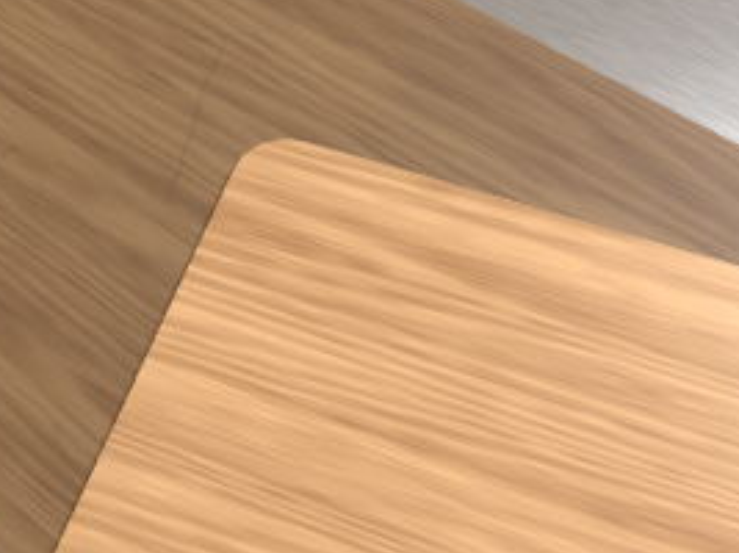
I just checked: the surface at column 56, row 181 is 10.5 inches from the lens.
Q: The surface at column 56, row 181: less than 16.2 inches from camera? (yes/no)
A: yes
